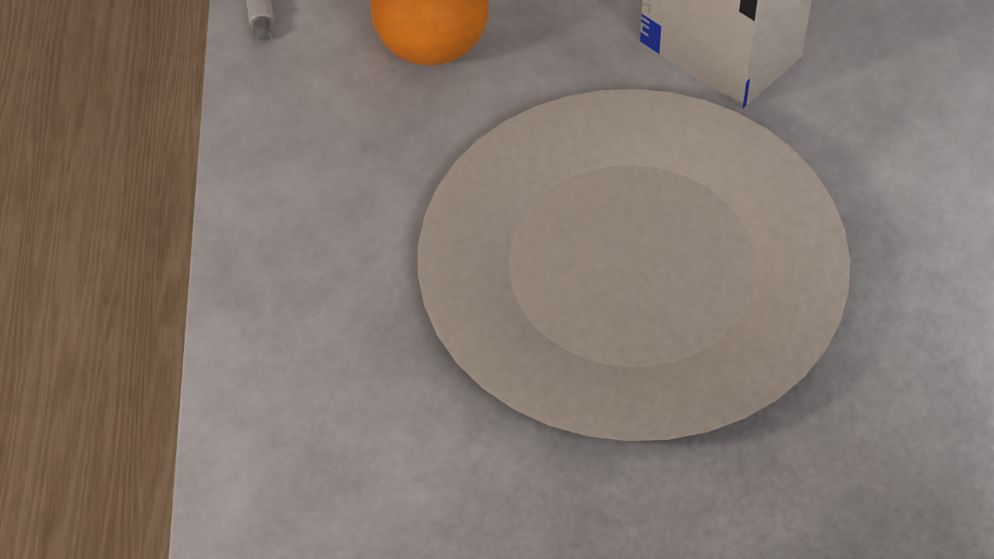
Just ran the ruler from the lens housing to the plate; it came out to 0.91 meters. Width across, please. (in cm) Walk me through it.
Distance ≈ 91.0 cm, as given
Edges: (418, 264), (849, 264)
Size in the image = 849 - 418 = 431 px
Focal length ≈ 1630 px
Physical size = distance · size in the image / focal length = 91.0 · 431 / 1630 = 24.1 cm
